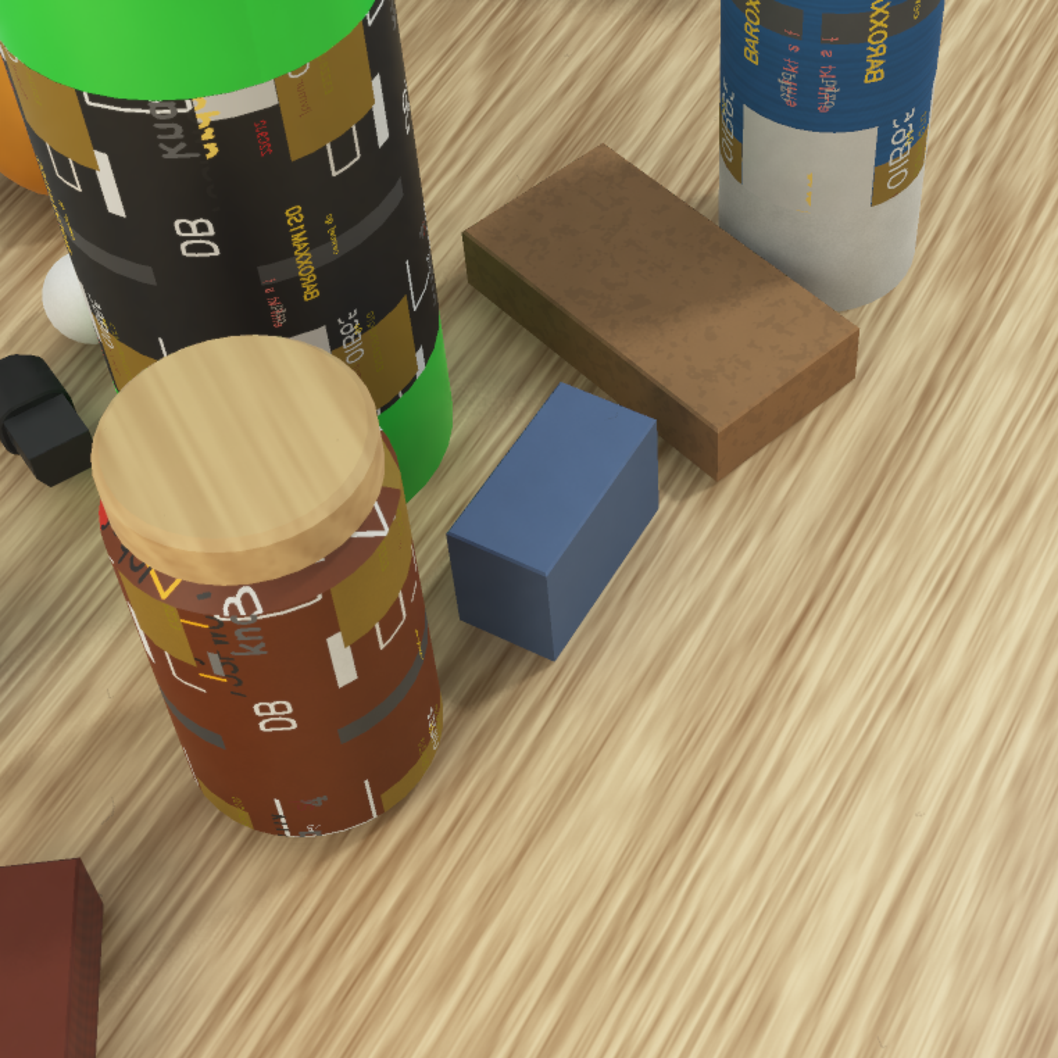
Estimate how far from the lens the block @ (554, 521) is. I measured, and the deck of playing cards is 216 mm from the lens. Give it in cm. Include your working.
True size ≈ 6.9 cm
Edge pixels: (480, 628), (628, 408)
Apparent size = sqrt((628 - 480)^2 + (628 - 408)^2) = 265 px
Focal length ≈ 2030 px
Depth = focal length * true size / apparent size = 2030 * 6.9 / 265 = 52.9 cm
